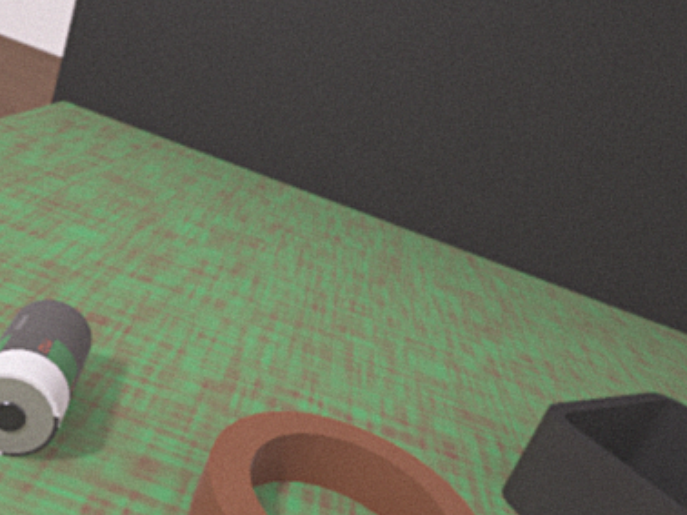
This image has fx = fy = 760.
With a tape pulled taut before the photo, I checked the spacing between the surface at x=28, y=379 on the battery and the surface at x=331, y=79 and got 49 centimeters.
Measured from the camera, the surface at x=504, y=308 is 57.5 centimeters away.
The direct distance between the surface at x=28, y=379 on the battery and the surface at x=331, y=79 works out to 49 centimeters.
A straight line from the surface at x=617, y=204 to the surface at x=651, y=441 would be 34.3 centimeters long.
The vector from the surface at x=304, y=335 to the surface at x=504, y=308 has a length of 23.2 centimeters.
